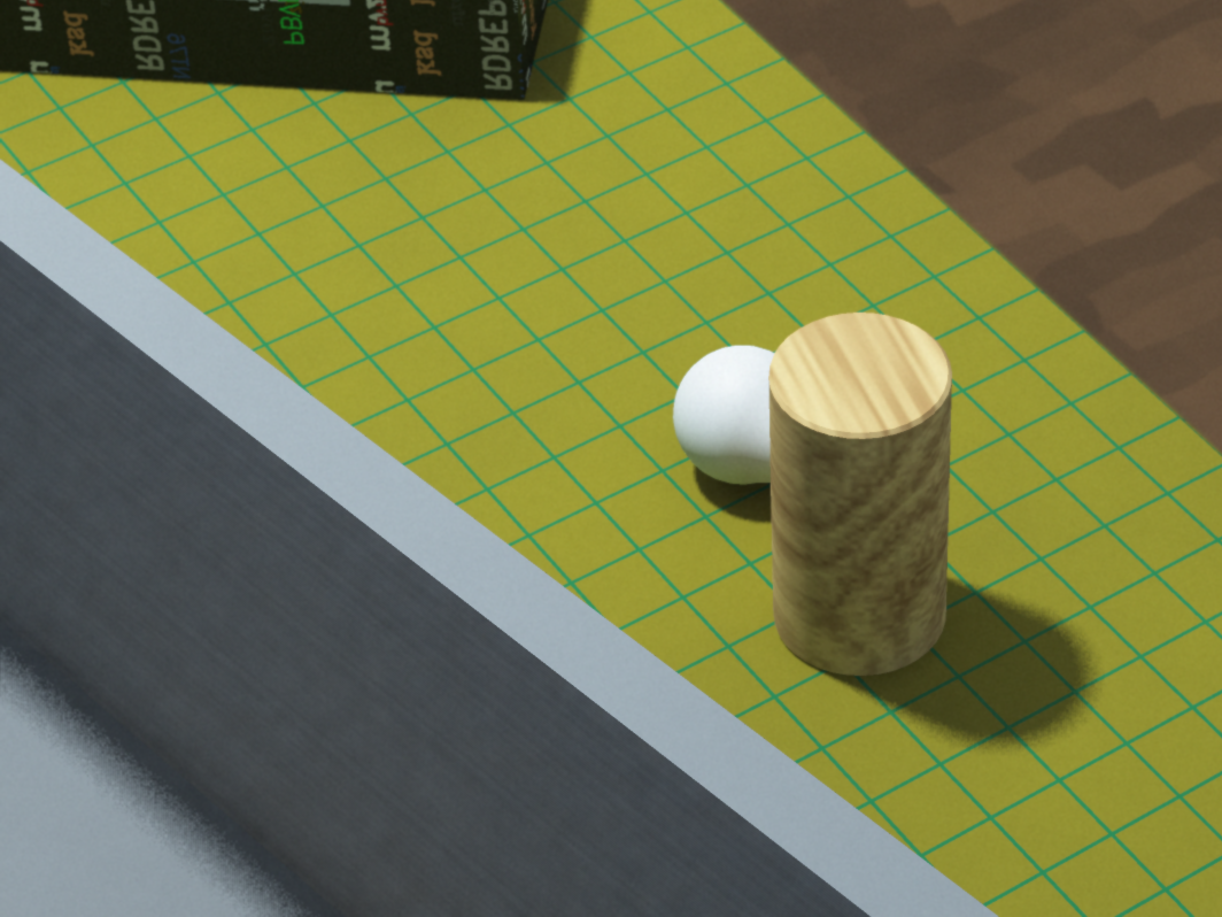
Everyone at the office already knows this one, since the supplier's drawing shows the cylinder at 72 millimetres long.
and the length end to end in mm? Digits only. 72
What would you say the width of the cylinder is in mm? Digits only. 33
